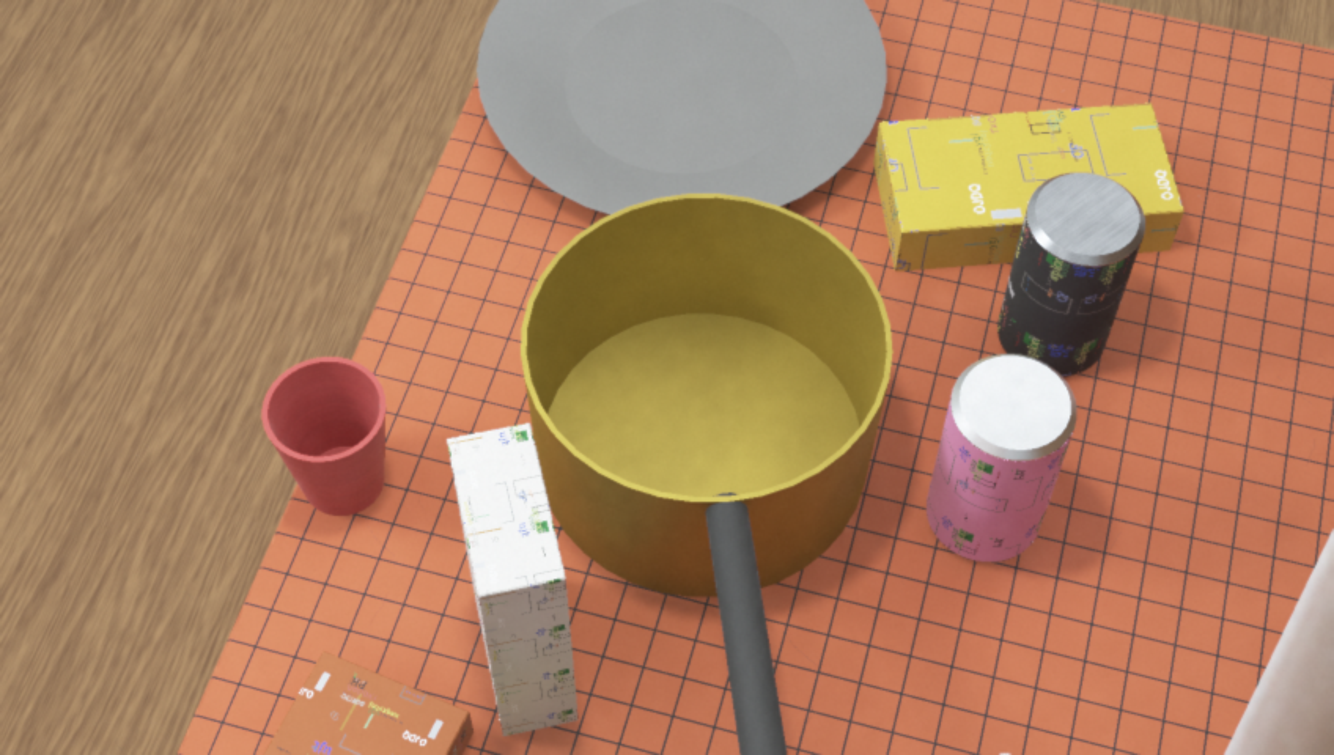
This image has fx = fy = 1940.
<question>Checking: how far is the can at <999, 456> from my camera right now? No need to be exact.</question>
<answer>about 100 cm</answer>
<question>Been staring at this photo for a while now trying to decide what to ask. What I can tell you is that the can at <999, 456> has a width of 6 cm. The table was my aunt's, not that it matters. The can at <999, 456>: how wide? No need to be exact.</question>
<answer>6 cm</answer>
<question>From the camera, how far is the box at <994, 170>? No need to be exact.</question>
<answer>about 114 cm</answer>
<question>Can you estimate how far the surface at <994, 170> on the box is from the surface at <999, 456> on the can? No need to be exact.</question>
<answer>about 25 cm</answer>
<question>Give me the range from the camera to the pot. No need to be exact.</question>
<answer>about 109 cm</answer>
